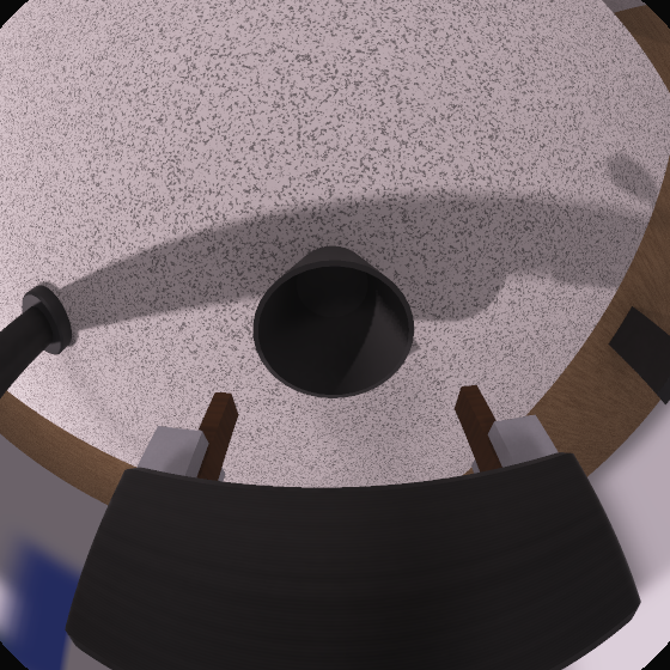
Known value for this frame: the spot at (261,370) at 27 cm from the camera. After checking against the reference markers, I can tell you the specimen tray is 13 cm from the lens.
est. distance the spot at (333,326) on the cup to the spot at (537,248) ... 20 cm
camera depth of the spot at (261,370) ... 27 cm
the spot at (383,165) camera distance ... 18 cm
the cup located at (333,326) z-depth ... 23 cm
